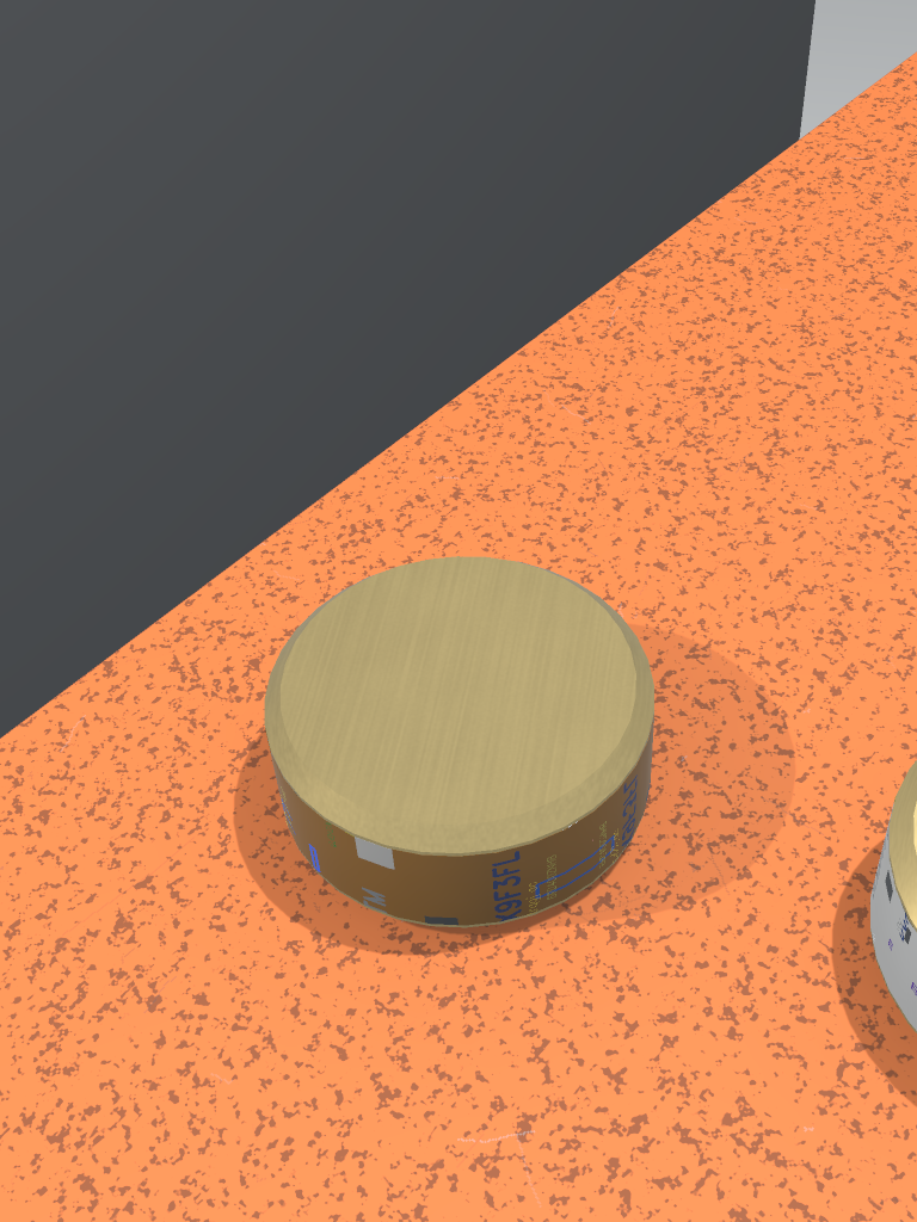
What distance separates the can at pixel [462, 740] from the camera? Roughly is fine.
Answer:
32 cm
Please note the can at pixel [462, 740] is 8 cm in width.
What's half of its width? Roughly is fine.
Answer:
4 cm
